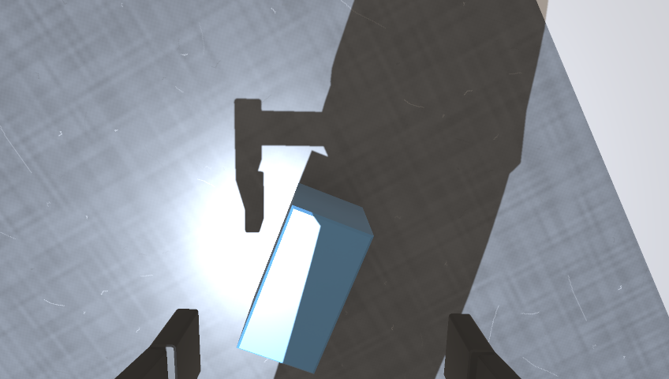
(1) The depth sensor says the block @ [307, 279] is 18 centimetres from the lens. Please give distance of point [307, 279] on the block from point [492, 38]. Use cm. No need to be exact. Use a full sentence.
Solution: Taking depth into account, point [307, 279] on the block and point [492, 38] are 15 centimetres apart.
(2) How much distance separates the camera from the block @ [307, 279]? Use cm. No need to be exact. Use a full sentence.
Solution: Measured from the camera, the block @ [307, 279] is 18 centimetres away.
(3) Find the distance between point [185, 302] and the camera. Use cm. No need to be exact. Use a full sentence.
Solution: Along the camera's viewing axis, point [185, 302] is 24 centimetres out.
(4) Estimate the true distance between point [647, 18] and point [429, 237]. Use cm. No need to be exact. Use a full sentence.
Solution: A string stretched from point [647, 18] to point [429, 237] would measure 15 centimetres.
